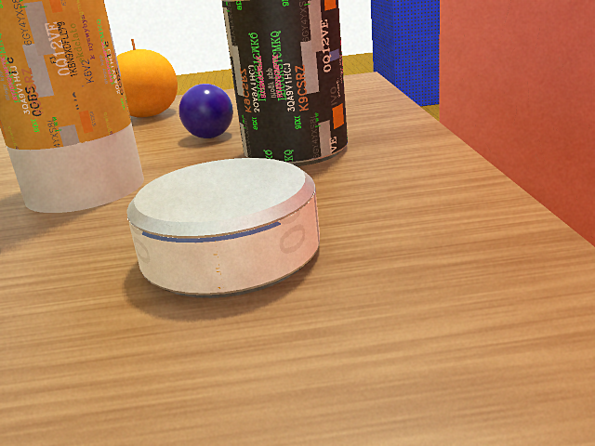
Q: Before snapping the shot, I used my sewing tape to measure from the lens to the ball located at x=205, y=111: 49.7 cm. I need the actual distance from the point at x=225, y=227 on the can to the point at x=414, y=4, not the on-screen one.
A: It comes to 330.1 cm.
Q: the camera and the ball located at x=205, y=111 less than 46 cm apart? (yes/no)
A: No.
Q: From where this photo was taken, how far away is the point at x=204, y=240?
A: 25.5 cm from the camera.
